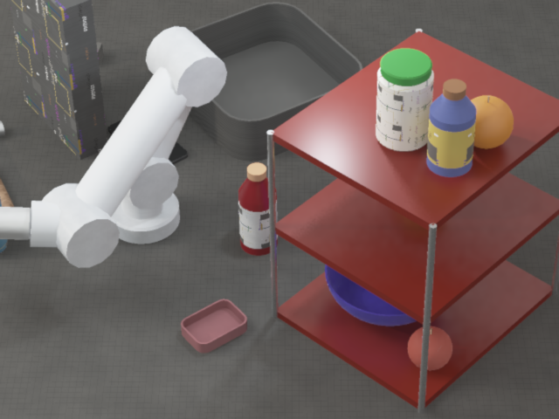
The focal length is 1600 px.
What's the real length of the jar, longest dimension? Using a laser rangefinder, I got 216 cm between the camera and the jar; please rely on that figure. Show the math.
Distance: about 216.0 cm (as stated)
Edges: (403, 151), (406, 48)
Size in the image = sqrt((406 - 403)^2 + (151 - 48)^2) = 103 px
True size = distance * size in the image / focal length = 216.0 * 103 / 1600 = 13.9 cm
